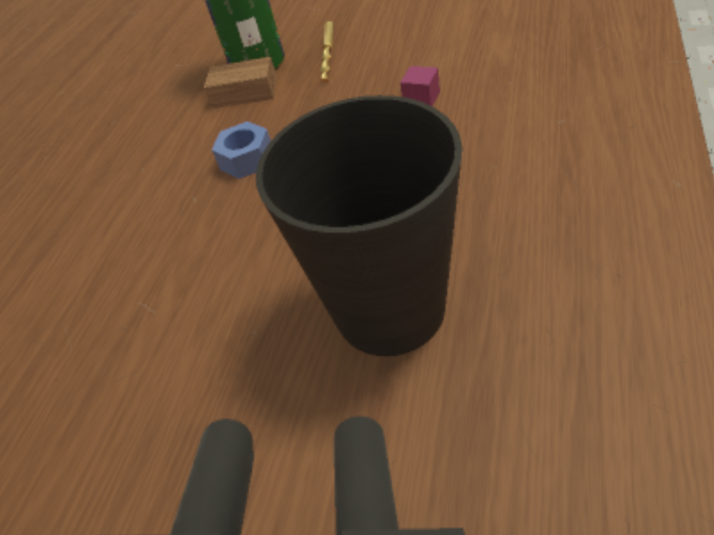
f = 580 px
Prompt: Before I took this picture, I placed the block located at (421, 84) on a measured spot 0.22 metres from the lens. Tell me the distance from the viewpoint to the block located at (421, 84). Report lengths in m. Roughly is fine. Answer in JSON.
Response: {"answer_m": 0.22}

